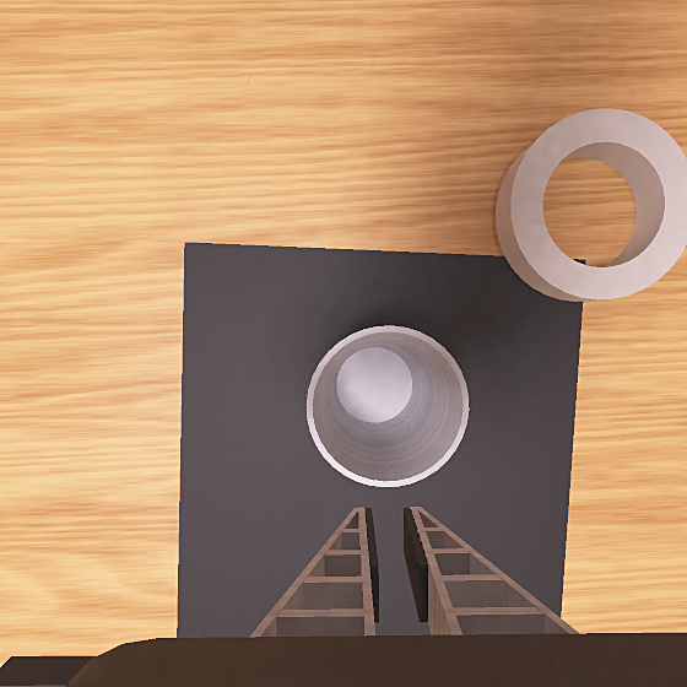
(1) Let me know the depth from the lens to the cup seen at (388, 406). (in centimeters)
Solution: 27.7 cm.
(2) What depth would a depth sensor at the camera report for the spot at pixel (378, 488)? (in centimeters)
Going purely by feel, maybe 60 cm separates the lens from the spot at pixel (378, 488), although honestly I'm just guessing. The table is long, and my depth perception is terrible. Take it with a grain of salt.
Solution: That's 28.4 cm.
